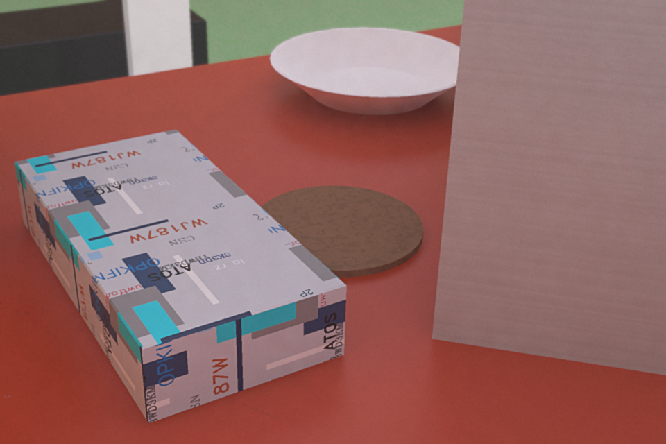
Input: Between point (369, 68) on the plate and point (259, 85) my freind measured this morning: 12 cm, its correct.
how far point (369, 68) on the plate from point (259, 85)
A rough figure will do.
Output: 12 cm
